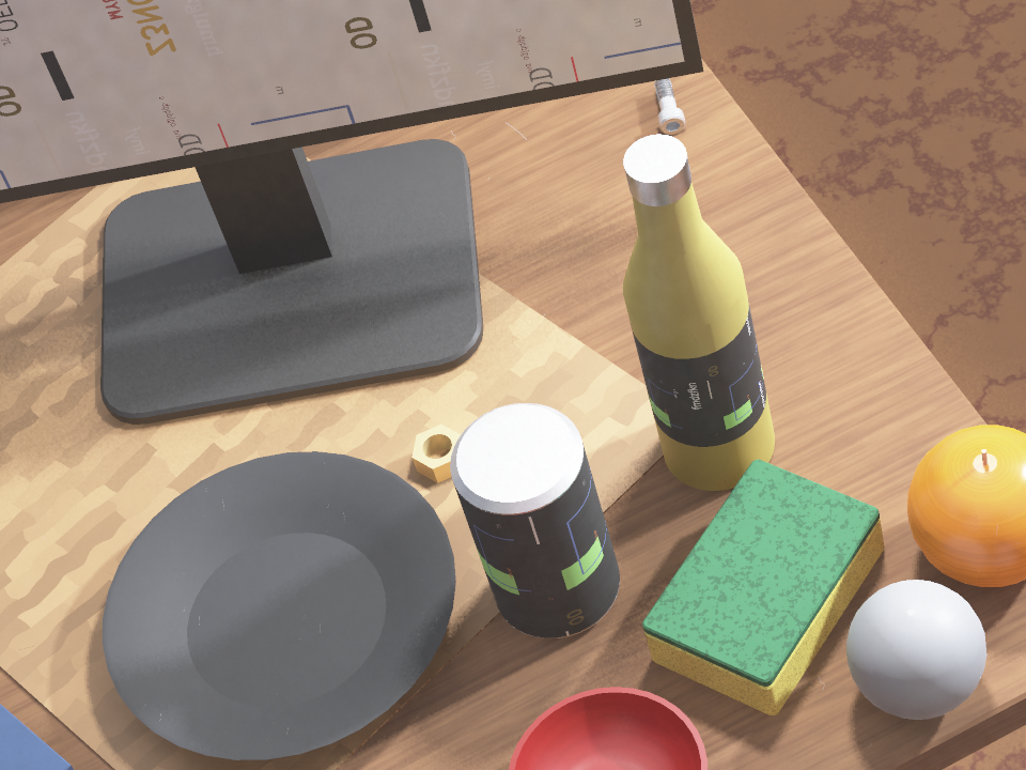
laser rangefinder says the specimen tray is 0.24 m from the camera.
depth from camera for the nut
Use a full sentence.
The camera is separated from the nut by 1.54 m.
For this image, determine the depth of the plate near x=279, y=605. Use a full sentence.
Along the camera's viewing axis, the plate near x=279, y=605 is 1.49 m out.
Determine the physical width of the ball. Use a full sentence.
For the ball, the width is 0.07 m.
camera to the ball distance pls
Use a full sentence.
In camera coordinates, the ball has a depth of 1.34 m.
